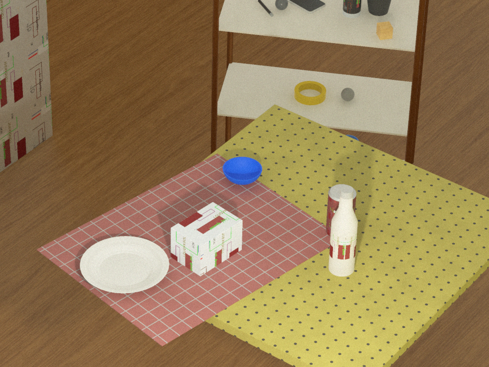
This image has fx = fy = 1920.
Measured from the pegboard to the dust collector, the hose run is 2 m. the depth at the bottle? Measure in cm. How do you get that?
True span ≈ 5.9 cm
Edge pixels: (330, 230), (356, 231)
Span in the image = √((356 - 330)² + (231 - 230)²) = 26 px
Depth = focal length · true span / span in the image = 1920 · 5.9 / 26 = 435.7 cm
